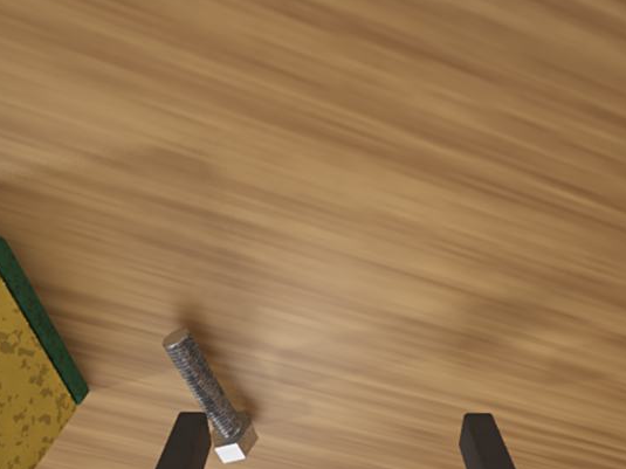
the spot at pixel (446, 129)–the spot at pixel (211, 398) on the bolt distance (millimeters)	100
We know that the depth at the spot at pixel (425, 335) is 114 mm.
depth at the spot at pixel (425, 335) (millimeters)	114
